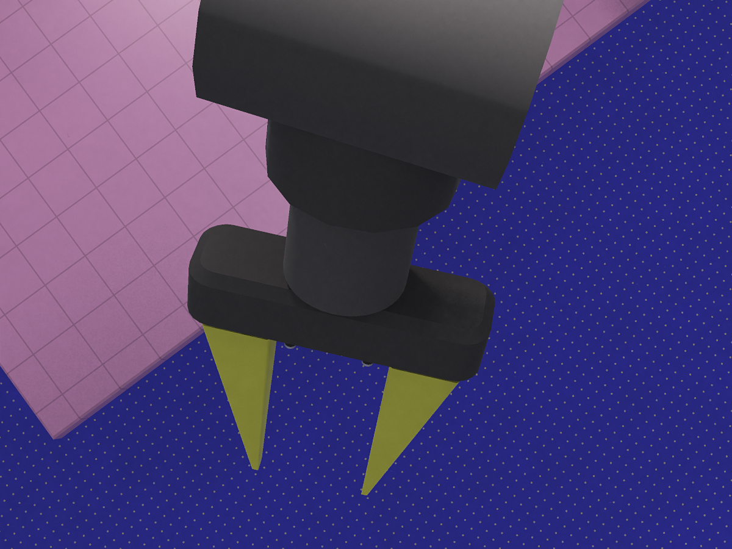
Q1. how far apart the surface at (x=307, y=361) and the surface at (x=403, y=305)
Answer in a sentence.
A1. It comes to 113.8 cm.

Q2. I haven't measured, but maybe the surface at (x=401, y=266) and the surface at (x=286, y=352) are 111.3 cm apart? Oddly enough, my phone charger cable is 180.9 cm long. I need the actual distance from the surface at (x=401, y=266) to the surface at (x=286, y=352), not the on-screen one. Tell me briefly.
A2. Roughly 116.1 cm in a straight line.

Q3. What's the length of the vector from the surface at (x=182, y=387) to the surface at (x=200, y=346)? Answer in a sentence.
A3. The distance is about 5.9 cm.

